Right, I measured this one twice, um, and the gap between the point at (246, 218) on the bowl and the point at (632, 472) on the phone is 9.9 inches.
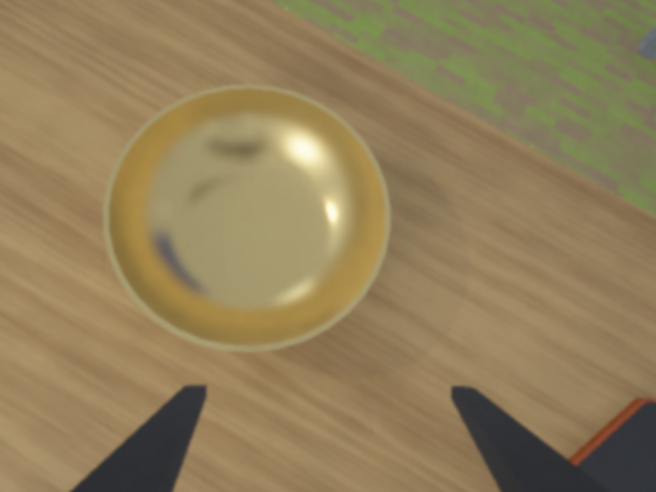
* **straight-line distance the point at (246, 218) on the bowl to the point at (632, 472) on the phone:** 9.9 inches
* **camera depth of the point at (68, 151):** 9.6 inches
